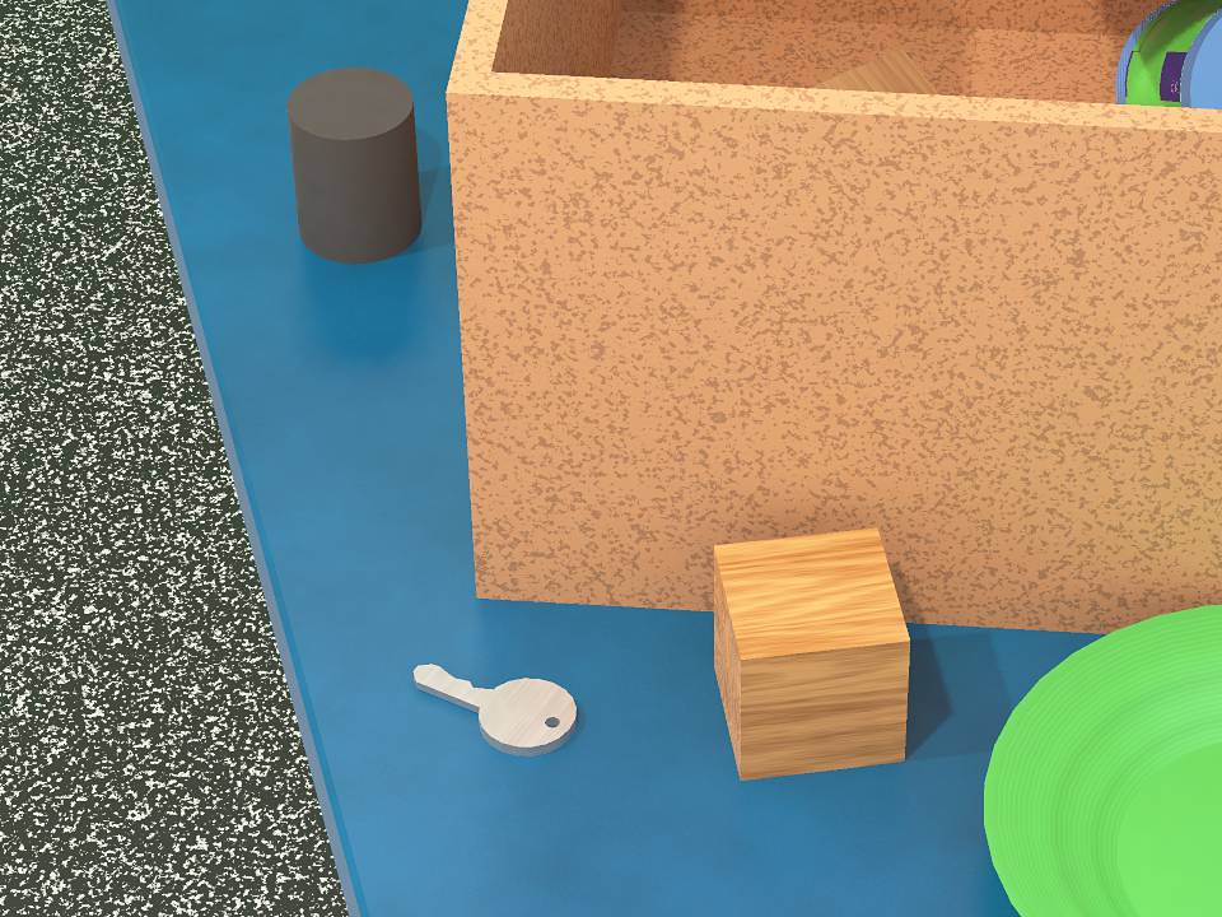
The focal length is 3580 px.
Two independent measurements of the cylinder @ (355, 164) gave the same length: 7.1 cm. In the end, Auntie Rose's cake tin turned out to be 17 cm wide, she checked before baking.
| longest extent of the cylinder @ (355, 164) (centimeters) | 7.1 |
